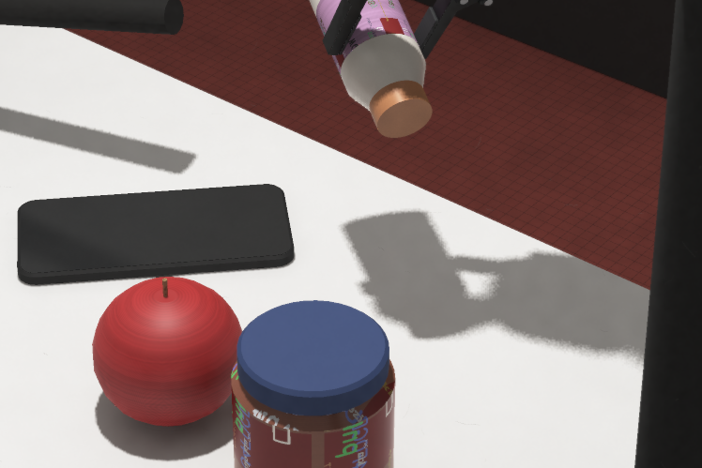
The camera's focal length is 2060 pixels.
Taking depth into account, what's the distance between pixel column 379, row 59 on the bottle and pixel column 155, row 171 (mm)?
253
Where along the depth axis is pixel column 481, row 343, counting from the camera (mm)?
1131
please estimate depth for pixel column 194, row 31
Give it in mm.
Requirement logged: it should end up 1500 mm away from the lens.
2774
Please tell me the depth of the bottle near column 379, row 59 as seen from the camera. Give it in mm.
1057
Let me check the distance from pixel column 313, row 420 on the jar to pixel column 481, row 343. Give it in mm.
195
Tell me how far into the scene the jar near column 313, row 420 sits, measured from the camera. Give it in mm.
960
